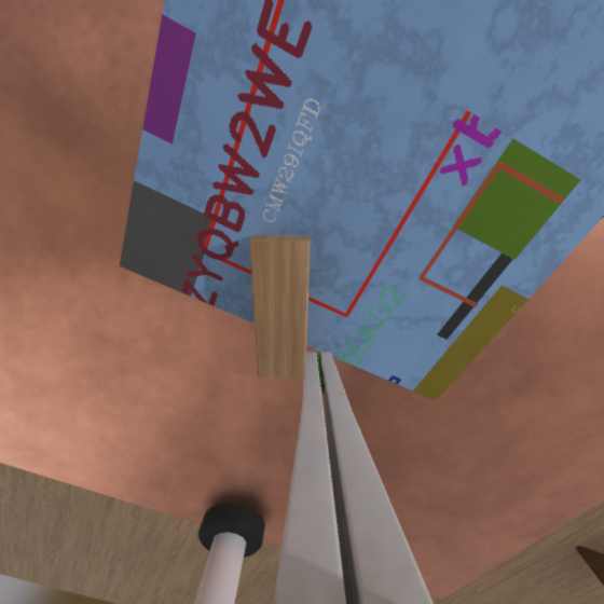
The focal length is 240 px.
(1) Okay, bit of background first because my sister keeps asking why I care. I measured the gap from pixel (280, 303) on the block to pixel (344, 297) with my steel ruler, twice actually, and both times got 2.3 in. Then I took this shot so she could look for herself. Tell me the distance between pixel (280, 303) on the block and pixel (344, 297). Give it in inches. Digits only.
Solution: 2.3
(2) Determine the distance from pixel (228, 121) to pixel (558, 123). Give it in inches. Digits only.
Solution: 8.6
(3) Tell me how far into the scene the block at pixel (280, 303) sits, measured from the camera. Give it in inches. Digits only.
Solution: 7.4
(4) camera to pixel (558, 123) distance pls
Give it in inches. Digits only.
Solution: 6.3
